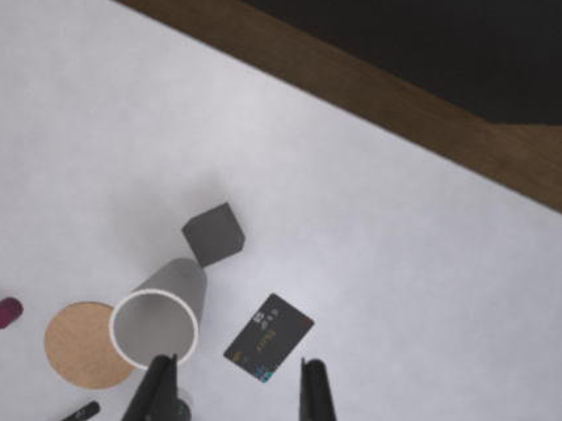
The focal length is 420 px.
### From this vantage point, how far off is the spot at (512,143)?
1169 mm

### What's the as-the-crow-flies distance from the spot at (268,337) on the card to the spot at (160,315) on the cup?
110 mm

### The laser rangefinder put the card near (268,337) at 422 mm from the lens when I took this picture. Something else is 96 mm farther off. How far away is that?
518 mm

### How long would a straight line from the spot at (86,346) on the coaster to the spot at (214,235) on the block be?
191 mm

